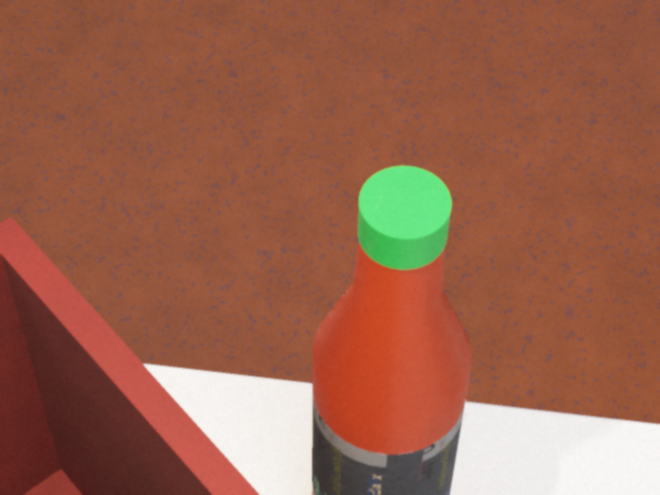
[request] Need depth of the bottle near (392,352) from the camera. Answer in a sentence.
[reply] Relative to the camera, the bottle near (392,352) sits at a depth of 533 millimeters.
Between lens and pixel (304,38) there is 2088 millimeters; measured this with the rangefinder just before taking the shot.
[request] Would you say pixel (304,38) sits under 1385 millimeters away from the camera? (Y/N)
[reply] N
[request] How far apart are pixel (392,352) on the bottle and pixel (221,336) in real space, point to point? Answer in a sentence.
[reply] The Euclidean distance from pixel (392,352) on the bottle to pixel (221,336) measures 1278 millimeters.
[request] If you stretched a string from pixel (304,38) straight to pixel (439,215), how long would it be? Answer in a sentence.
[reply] The straight-line distance between pixel (304,38) and pixel (439,215) is 1623 millimeters.
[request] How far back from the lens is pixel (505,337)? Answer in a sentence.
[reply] The camera depth at pixel (505,337) is 1804 millimeters.
